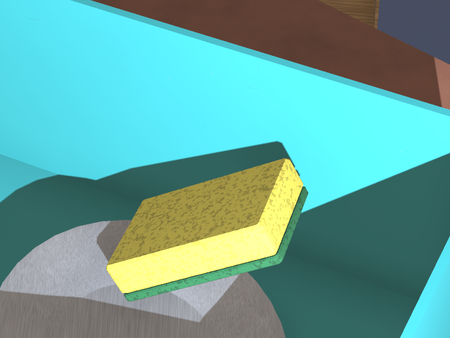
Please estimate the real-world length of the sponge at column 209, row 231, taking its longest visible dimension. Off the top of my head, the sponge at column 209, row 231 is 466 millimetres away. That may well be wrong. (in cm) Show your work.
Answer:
Depth: about 75.7 cm
Endpoints: (108, 262), (304, 204)
Apparent size = sqrt((304 - 108)^2 + (262 - 204)^2) = 204 px
Focal length: about 1250 px
Real size = depth * apparent size / focal length = 75.7 * 204 / 1250 = 12.4 cm
